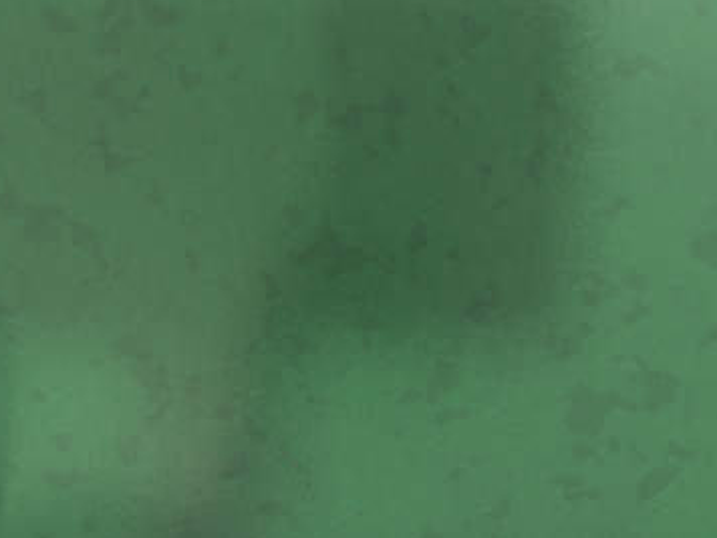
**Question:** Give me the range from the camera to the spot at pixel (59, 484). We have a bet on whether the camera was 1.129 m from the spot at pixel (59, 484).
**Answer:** about 0.142 m

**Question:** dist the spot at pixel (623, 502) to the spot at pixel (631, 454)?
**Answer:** about 0.007 m

